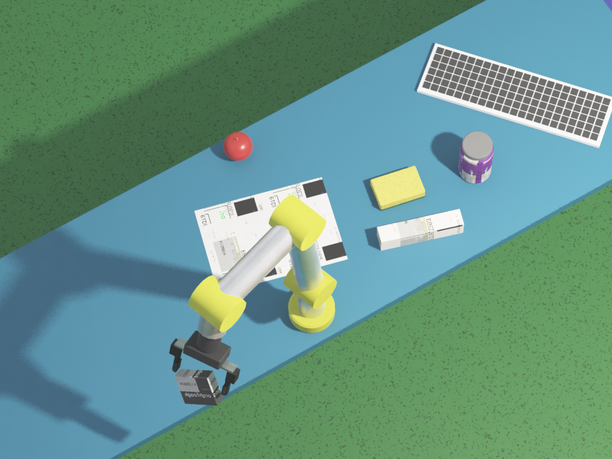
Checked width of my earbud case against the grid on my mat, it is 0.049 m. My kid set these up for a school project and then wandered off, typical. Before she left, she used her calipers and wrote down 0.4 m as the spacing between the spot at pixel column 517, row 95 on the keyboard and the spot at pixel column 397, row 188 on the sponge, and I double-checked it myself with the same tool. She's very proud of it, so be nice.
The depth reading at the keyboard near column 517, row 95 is 5.4 m.
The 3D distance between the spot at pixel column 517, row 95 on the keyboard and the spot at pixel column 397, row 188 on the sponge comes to 0.4 m.
